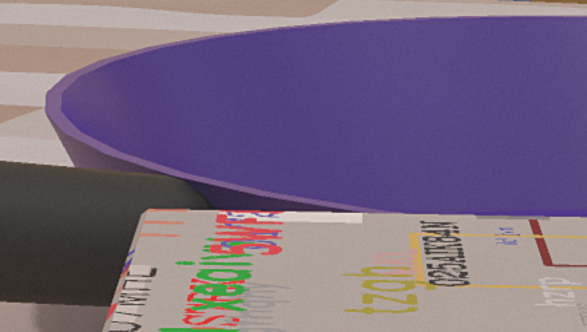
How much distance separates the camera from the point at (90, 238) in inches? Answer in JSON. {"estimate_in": 16}
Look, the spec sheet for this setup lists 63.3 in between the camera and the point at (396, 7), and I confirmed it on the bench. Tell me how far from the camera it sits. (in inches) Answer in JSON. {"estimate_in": 63.3}
